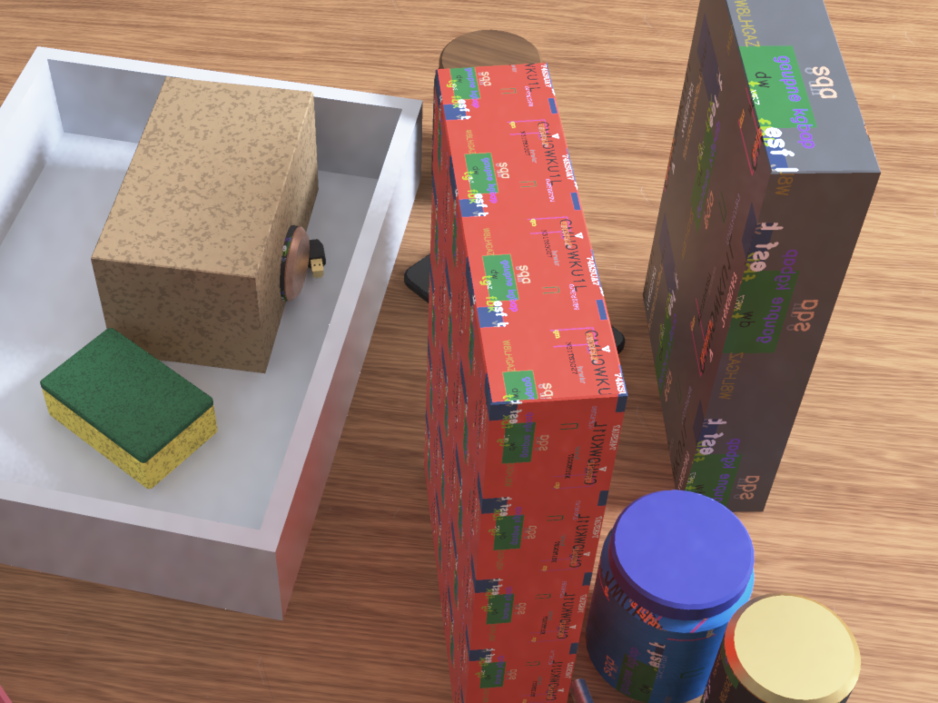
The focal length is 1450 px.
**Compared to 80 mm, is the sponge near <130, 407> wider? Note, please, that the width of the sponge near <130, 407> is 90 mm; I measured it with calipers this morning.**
yes

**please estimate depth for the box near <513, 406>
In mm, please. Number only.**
722

